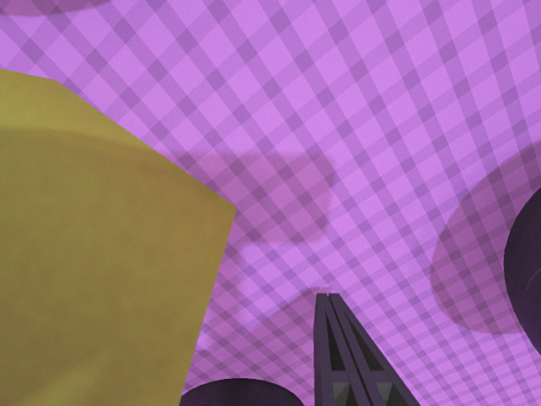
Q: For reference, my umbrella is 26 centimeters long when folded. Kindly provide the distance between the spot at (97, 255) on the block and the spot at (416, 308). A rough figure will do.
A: 11 centimeters
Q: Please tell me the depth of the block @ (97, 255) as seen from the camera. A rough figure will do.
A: 3 centimeters
